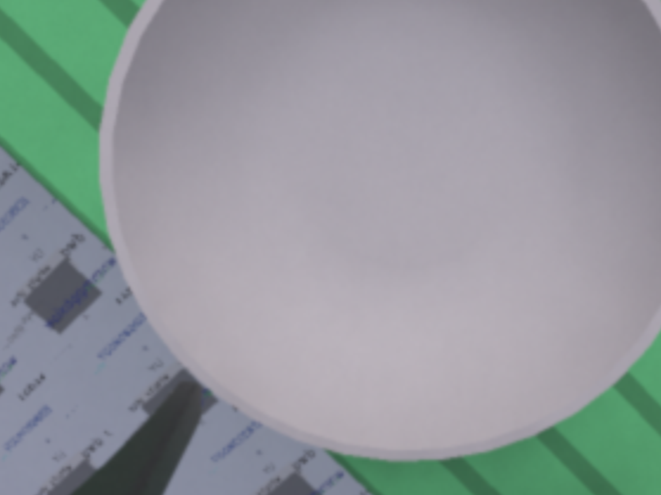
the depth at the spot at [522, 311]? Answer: The camera sees the spot at [522, 311] at a depth of 9.1 inches.
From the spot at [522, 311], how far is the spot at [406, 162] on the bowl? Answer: The 3D distance between the spot at [406, 162] on the bowl and the spot at [522, 311] comes to 1.9 inches.
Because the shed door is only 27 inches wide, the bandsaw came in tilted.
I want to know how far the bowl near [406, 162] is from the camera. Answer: The distance from the camera to the bowl near [406, 162] is 9.1 inches.
